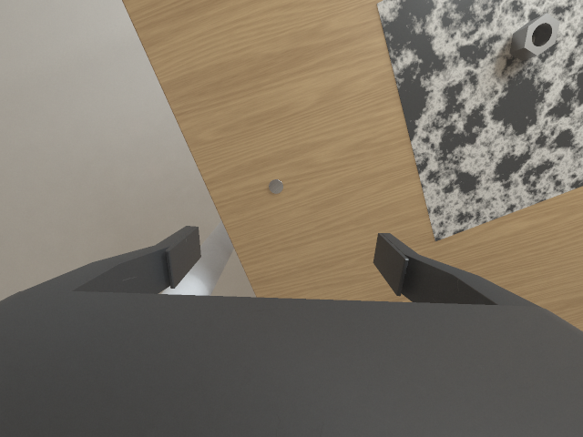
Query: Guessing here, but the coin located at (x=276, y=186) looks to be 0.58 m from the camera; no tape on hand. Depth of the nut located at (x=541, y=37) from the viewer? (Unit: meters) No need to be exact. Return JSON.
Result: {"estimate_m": 0.29}
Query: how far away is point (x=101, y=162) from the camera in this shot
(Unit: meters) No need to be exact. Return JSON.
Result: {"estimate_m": 1.08}
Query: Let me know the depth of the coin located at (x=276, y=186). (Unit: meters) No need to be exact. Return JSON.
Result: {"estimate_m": 0.36}
